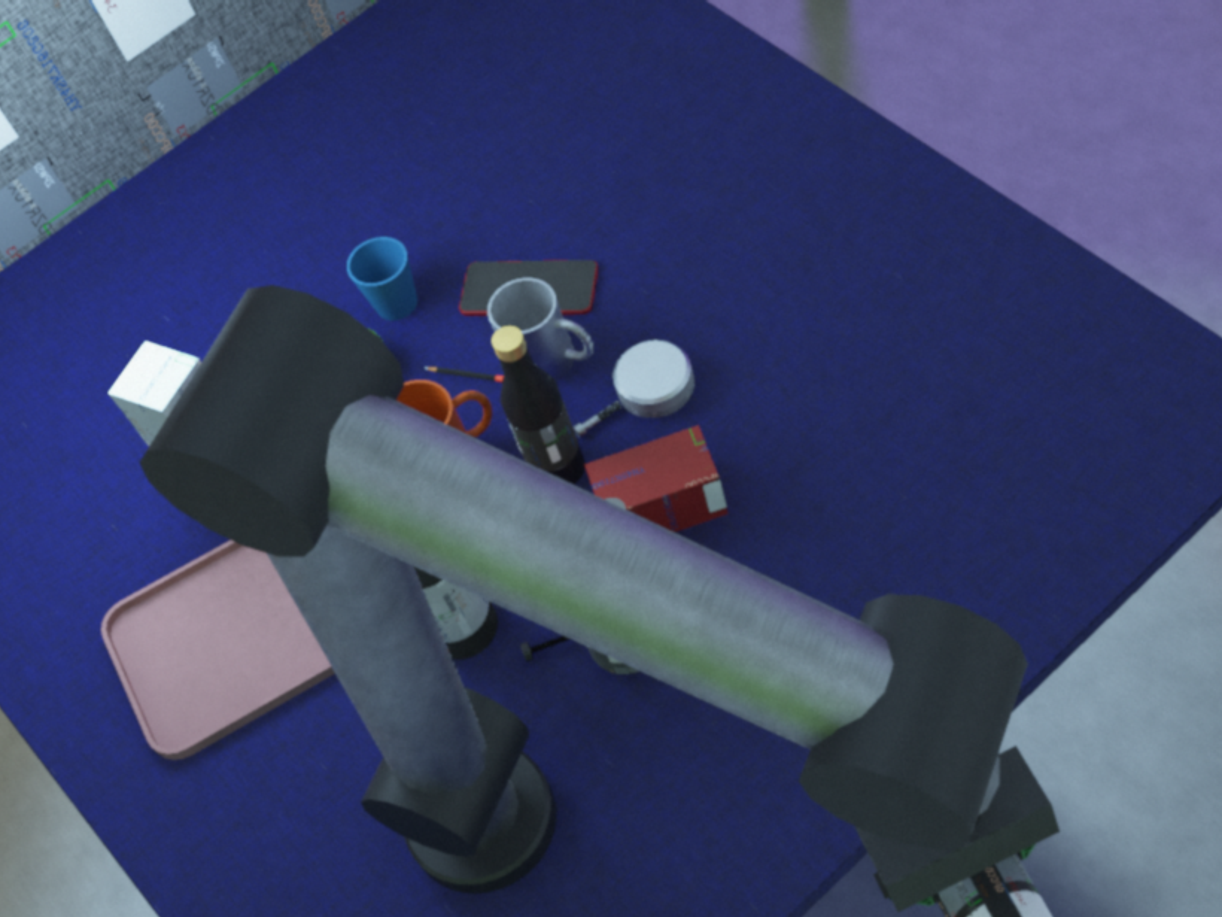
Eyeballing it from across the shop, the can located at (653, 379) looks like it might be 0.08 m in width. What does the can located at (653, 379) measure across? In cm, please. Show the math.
Depth: about 181.3 cm
Edges: (617, 391), (690, 366)
Apparent size = sqrt((690 - 617)^2 + (391 - 366)^2) = 77 px
Focal length: about 1680 px
Physical size = depth * apparent size / focal length = 181.3 * 77 / 1680 = 8.3 cm
